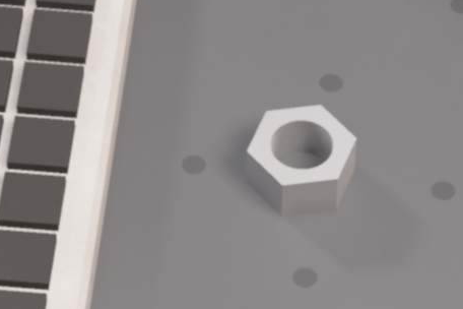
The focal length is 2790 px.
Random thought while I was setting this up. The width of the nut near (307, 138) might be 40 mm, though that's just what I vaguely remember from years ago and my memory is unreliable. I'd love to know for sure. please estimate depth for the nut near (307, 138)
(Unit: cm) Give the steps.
Physical size ~ 2.9 cm
Endpoints: (247, 166), (354, 154)
Size in the image = sqrt((354 - 247)**2 + (166 - 154)**2) = 108 px
Depth = focal length * physical size / size in the image = 2790 * 2.9 / 108 = 74.9 cm
